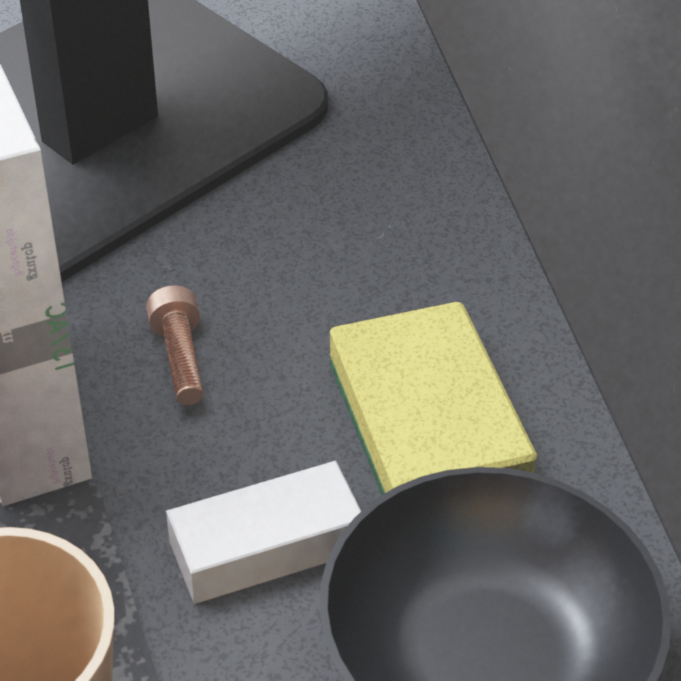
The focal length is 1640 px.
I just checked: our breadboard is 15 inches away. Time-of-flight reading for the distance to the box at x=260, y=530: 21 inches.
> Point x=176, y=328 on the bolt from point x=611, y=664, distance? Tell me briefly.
Straight line: 7.9 inches.
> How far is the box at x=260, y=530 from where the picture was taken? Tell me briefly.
That's 21 inches.
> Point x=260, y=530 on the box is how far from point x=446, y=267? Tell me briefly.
I get 6.3 inches.
